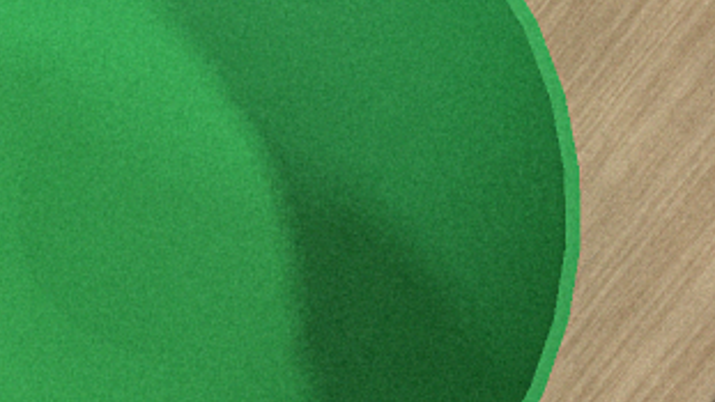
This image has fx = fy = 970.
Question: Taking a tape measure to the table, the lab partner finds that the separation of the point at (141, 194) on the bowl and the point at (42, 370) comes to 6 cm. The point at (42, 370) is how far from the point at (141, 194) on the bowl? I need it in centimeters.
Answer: 6

